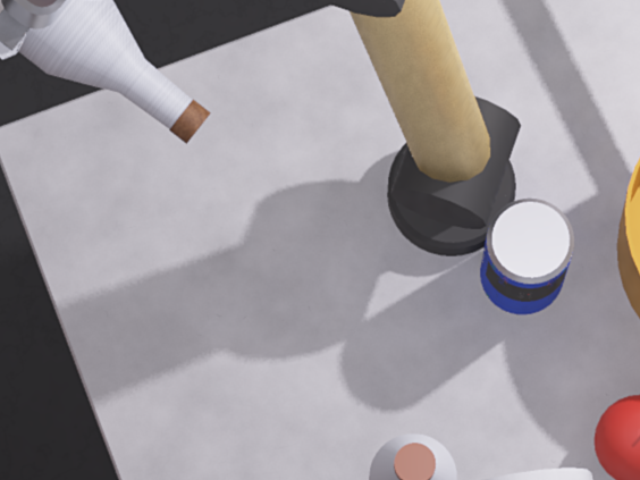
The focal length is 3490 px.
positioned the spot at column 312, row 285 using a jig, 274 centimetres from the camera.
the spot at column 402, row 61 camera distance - 234 centimetres
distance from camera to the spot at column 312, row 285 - 274 centimetres
